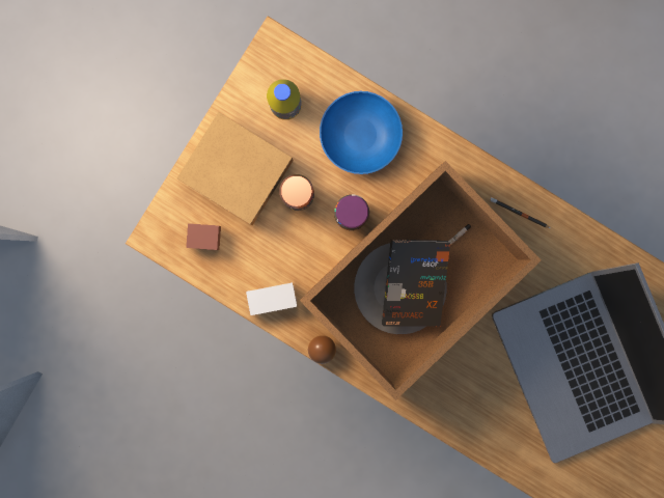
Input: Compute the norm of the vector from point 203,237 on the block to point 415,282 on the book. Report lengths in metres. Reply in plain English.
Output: Roughly 0.43 m.
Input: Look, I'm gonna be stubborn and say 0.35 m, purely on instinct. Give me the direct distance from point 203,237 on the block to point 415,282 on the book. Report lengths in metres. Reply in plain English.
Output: About 0.43 m, straight-line.
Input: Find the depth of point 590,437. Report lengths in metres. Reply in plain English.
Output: 2.48 m or so.
